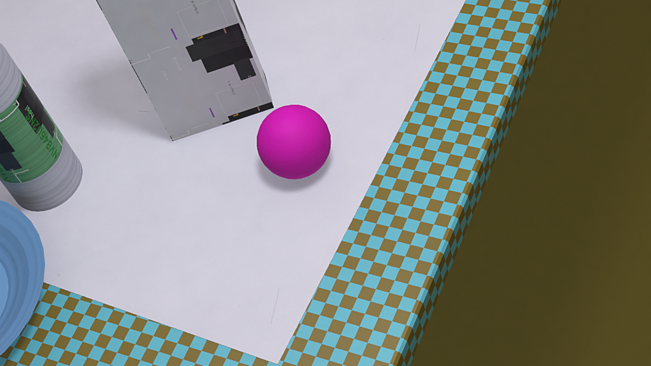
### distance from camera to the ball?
Around 86.8cm.

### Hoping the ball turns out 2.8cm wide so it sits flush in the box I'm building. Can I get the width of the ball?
Around 5.3cm.

